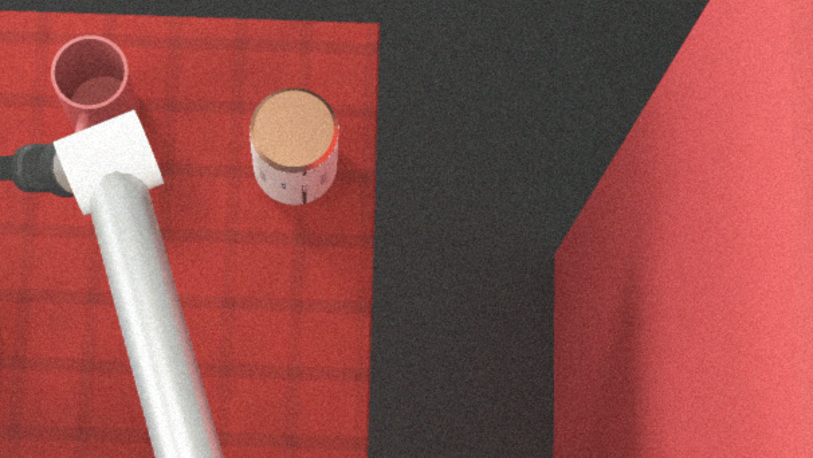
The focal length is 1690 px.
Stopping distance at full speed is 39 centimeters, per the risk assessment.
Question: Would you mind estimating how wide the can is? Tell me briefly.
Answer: 7 centimeters wide.

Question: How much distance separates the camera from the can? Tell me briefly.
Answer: Somewhere near 140 centimeters.

